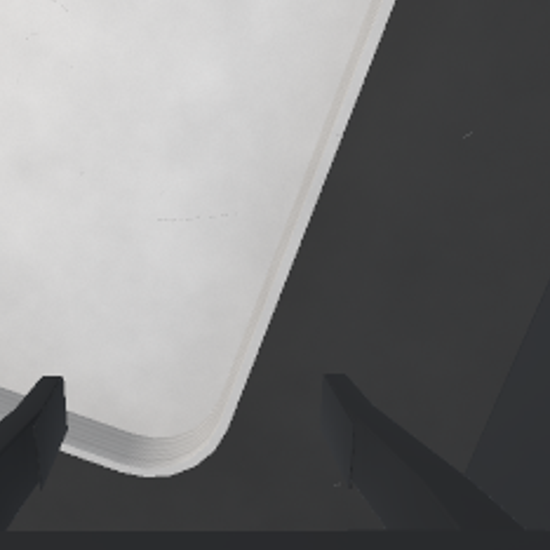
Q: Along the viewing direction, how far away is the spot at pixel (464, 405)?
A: Estimated at 23.6 cm.
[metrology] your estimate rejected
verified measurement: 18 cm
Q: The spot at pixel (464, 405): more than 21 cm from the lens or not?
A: no
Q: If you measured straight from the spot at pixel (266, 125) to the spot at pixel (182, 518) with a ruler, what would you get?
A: Straight line: 14.7 cm.
